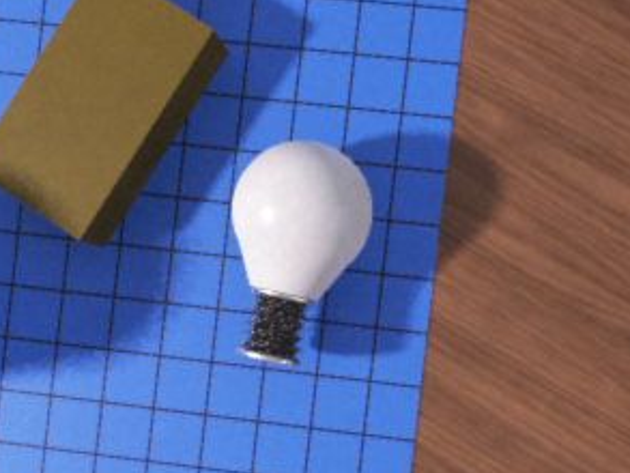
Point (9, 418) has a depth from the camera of 17 inches.
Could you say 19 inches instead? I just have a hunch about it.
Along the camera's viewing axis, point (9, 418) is 17 inches out.
